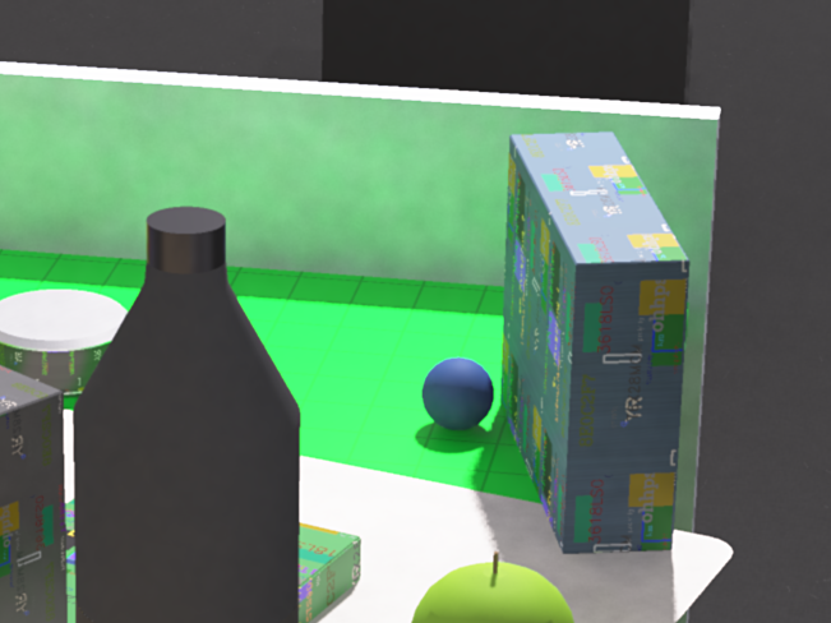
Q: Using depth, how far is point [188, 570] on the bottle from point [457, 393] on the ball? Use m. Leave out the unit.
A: 0.59
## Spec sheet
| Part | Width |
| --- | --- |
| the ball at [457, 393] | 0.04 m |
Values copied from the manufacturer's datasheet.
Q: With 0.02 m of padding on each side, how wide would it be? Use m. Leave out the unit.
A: 0.08
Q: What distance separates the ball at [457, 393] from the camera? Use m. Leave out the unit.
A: 1.95
